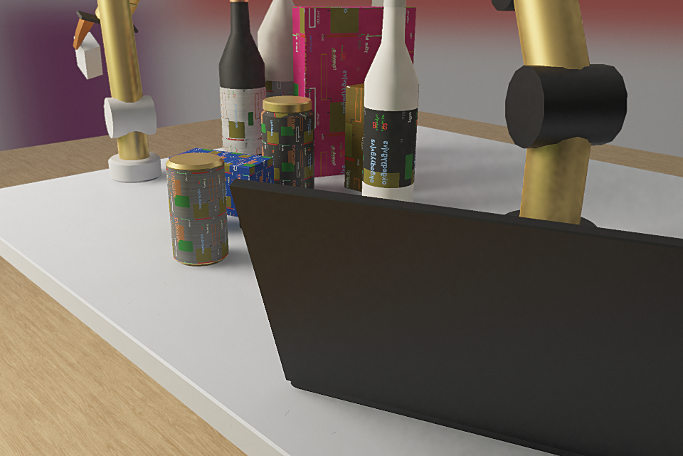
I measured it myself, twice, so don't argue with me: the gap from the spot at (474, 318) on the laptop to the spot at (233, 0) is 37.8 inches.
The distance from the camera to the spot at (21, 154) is 225.6 inches.
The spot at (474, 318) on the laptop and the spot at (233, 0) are 37.8 inches apart.
